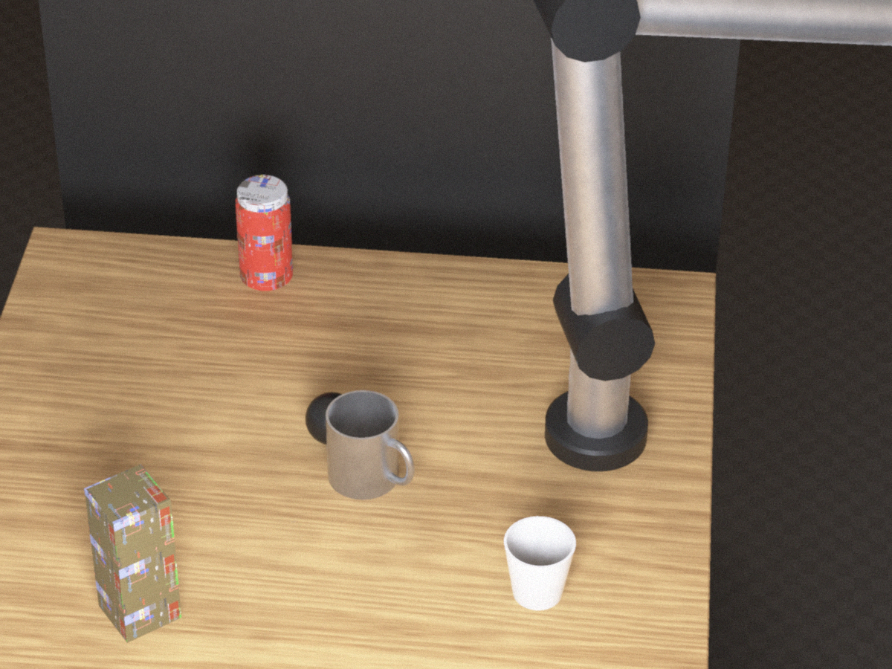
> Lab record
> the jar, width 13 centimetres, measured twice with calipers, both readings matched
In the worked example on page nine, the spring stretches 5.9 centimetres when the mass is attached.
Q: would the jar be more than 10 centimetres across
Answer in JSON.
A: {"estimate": true}
